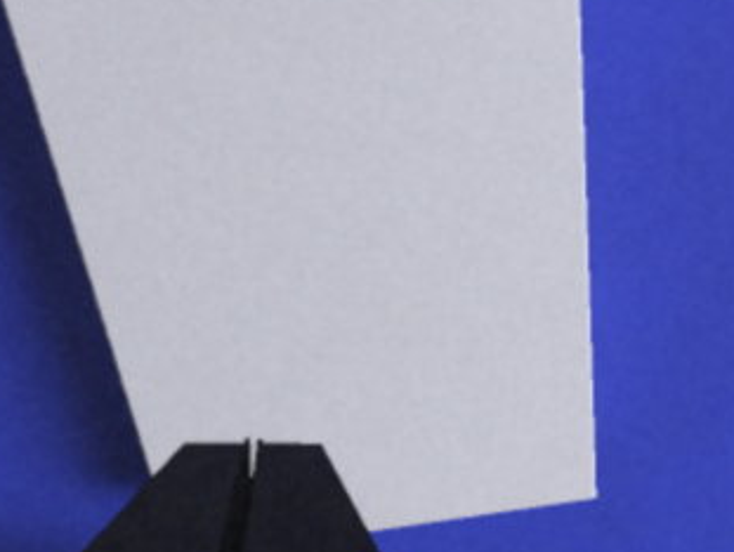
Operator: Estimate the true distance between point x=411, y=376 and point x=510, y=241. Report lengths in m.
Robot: 0.046 m.
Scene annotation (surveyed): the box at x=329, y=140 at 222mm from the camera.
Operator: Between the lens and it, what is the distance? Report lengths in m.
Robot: 0.222 m.
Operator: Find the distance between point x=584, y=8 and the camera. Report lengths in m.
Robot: 0.244 m.
